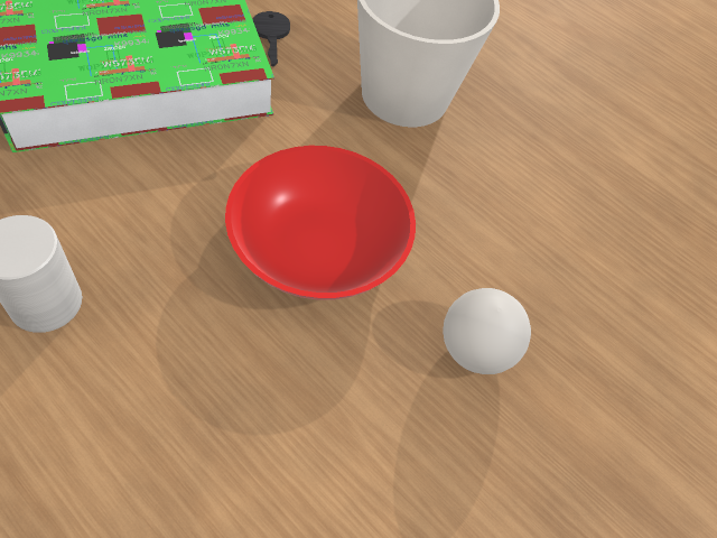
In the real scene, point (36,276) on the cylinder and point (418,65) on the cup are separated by 22.9 cm, point to point.
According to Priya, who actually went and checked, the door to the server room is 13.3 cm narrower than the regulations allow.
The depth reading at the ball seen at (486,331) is 30.6 cm.
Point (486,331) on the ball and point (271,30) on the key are 27.6 cm apart.
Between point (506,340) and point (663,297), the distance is 13 cm.
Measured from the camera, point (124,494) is 28.5 cm away.
